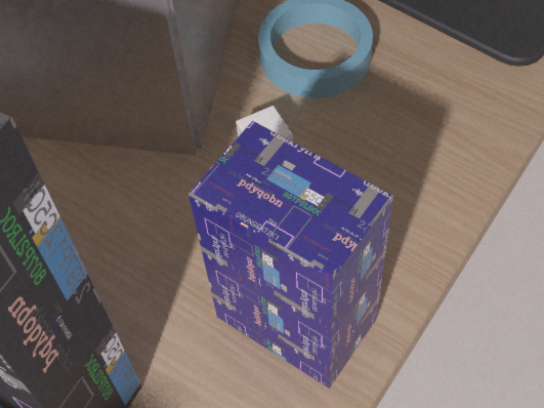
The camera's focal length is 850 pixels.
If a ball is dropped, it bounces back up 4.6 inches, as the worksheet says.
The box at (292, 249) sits 17.6 inches from the camera.
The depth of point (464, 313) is 56.9 inches.
